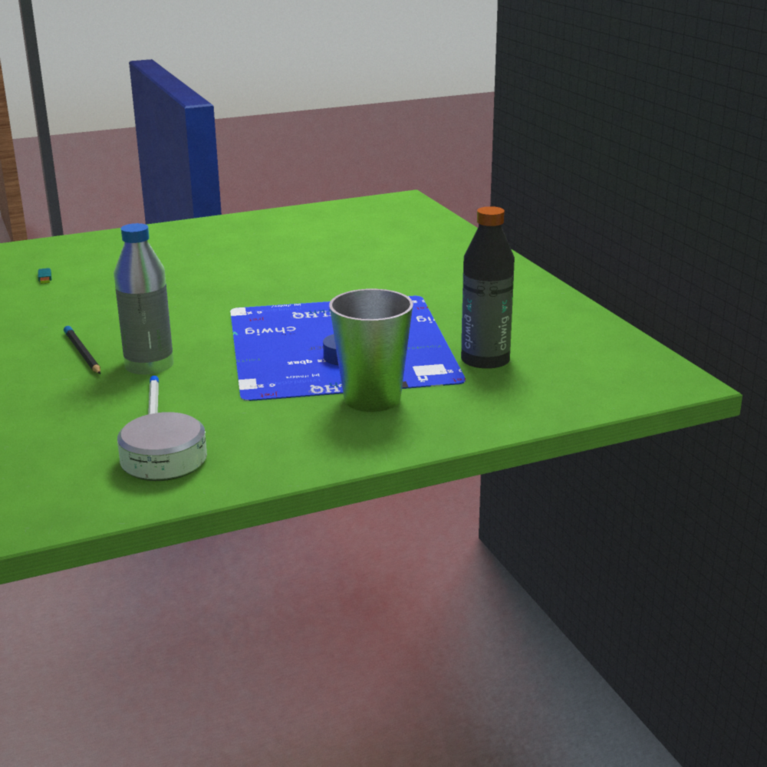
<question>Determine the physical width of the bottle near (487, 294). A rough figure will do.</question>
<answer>2 in</answer>
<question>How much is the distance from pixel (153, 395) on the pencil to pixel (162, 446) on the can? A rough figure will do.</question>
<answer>roughly 7 in</answer>
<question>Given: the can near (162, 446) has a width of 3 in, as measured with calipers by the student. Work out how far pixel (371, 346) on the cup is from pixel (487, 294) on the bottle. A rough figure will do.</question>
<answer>Straight line: 6 in.</answer>
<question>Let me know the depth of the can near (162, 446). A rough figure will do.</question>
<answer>39 in.</answer>
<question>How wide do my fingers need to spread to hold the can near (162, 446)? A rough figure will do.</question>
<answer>3 in wide.</answer>
